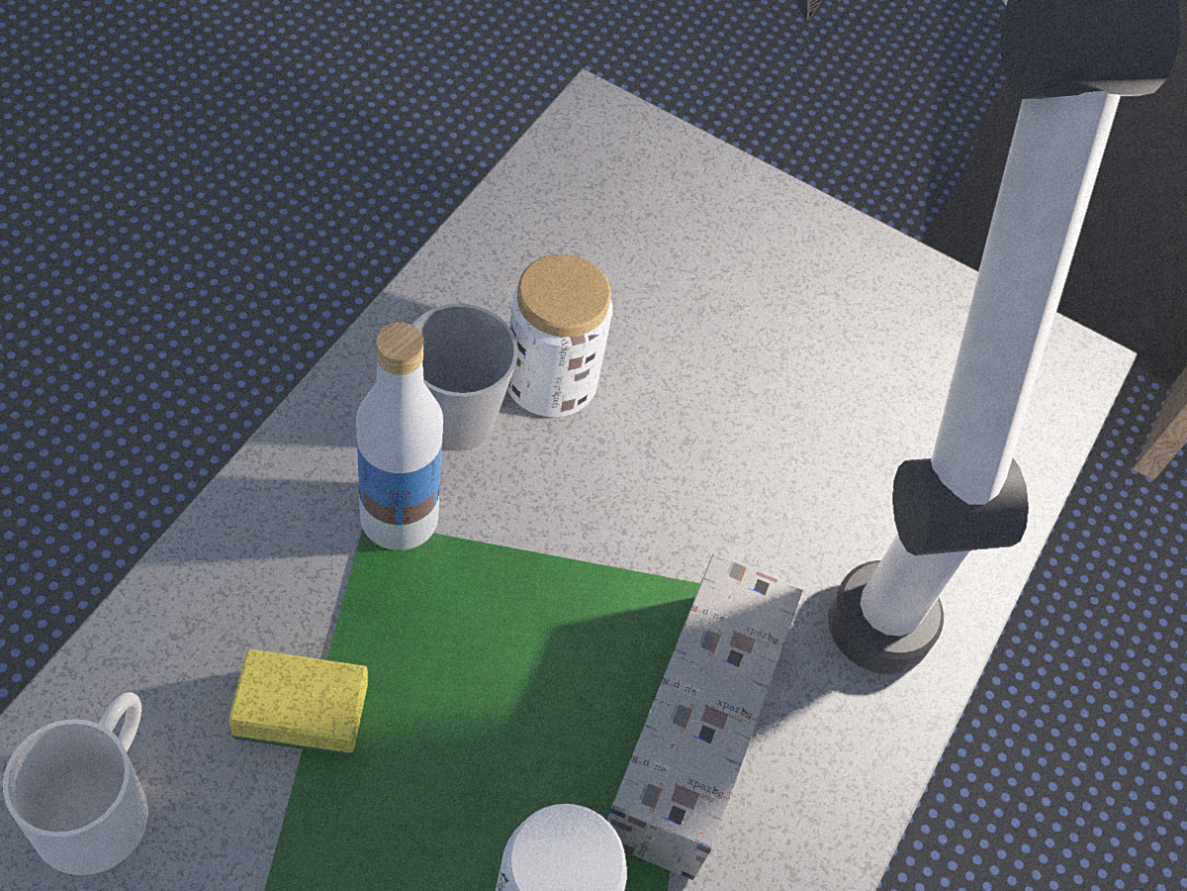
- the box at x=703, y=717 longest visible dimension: 21.7 centimeters.
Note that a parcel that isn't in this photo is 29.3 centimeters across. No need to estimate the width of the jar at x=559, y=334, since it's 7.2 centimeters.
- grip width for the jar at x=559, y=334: 7.2 centimeters.
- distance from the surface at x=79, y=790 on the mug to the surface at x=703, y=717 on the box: 42.7 centimeters.
